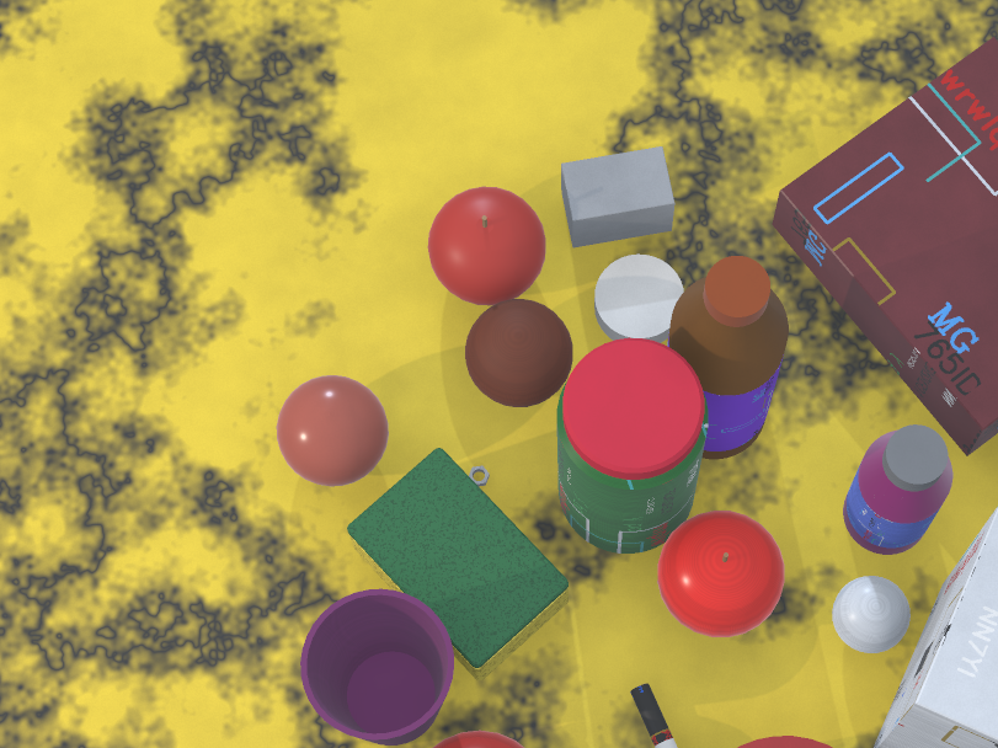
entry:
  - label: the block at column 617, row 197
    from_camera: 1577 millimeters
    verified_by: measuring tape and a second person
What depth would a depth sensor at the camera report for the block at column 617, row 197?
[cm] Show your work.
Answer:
Distance = 157.7 cm (given)
So the depth is 157.7 cm.
